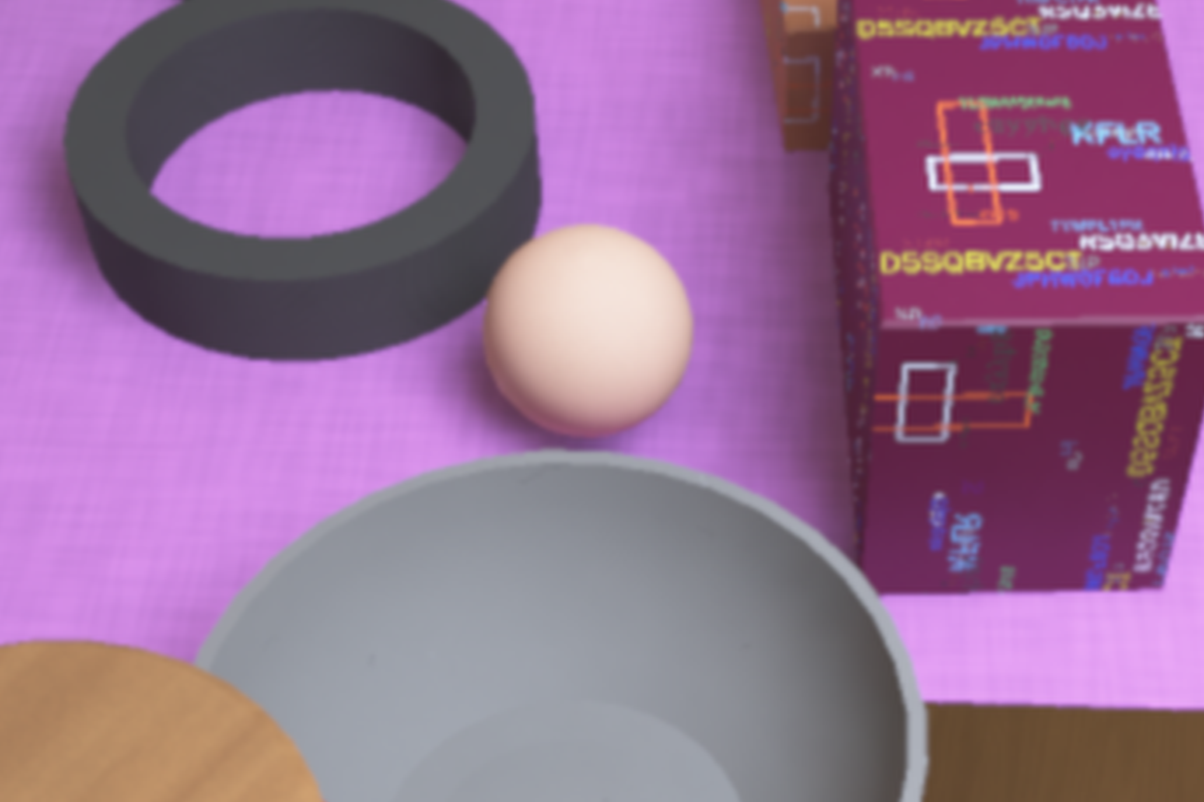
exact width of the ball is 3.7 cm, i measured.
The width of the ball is 3.7 cm.
